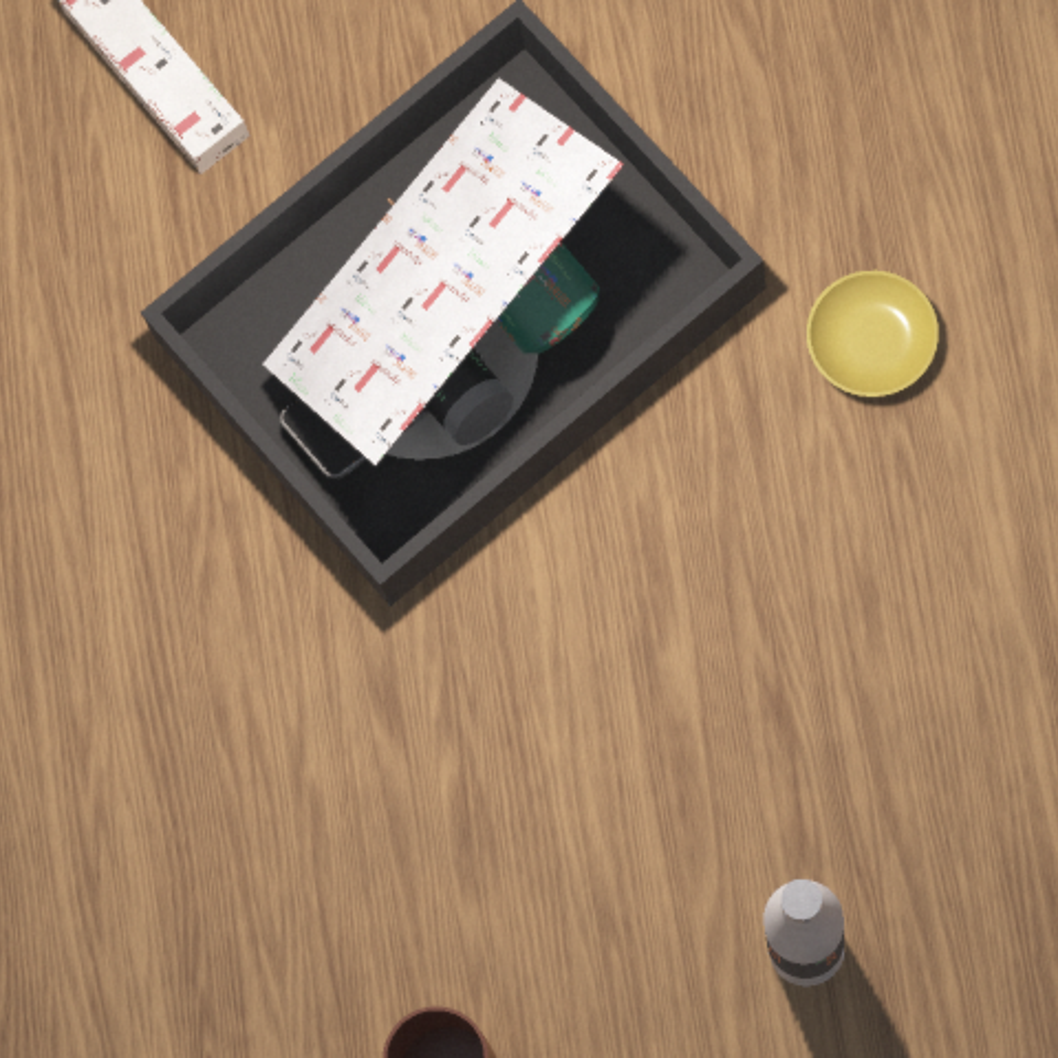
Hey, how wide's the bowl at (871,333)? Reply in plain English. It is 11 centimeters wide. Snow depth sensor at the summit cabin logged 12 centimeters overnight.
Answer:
From what you told me, 11 centimeters.
